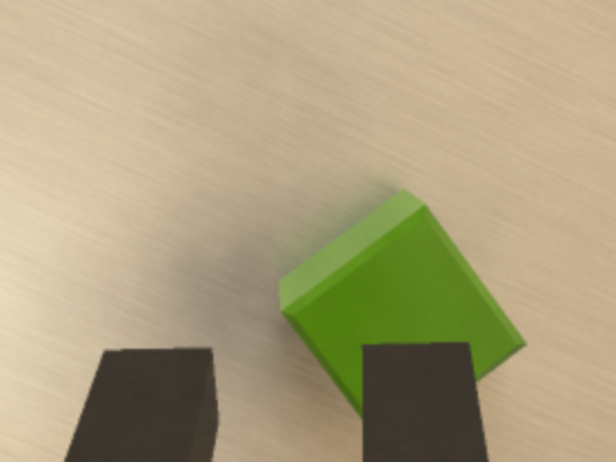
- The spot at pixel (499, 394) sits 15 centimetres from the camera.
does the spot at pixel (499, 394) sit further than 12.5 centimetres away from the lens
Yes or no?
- Yes.
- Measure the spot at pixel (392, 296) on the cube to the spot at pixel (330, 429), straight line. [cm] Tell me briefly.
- Straight line: 3.2 centimetres.
